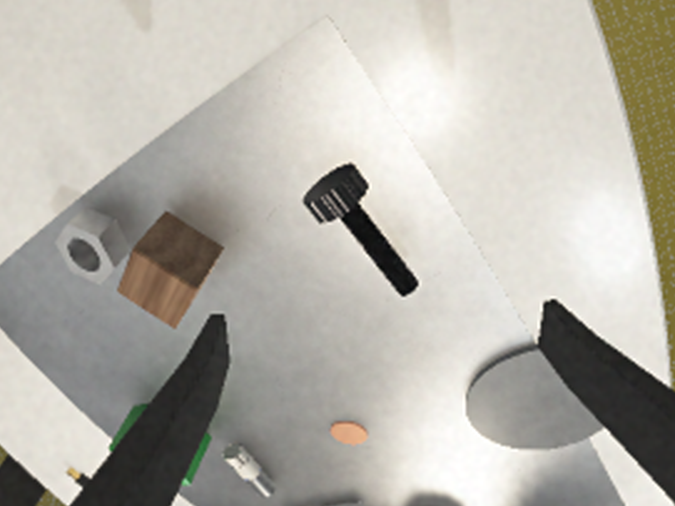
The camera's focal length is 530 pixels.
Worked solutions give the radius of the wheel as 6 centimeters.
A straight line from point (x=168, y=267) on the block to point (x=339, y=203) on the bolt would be 8 centimeters long.
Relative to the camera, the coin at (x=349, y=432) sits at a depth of 30.3 centimeters.
